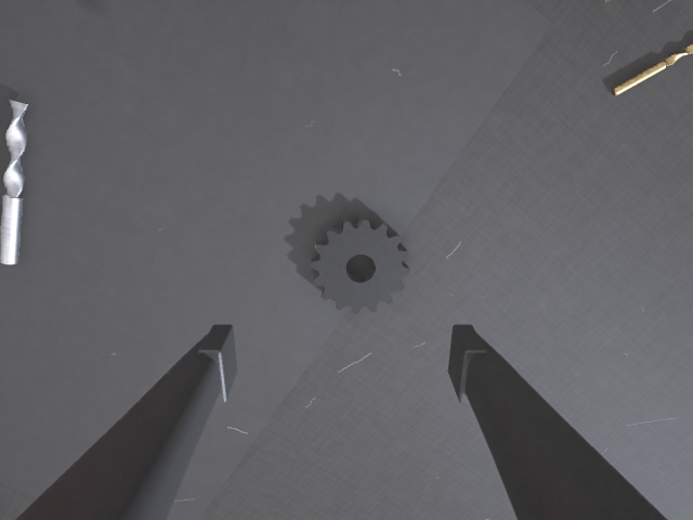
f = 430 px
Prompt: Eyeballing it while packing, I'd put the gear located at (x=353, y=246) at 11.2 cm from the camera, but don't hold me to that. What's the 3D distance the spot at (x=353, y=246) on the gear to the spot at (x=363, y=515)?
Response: 17.4 cm

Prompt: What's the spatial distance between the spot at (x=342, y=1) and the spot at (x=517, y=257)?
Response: 14.1 cm

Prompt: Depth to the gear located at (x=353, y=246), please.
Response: 20.1 cm

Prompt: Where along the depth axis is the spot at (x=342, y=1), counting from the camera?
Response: 17.6 cm

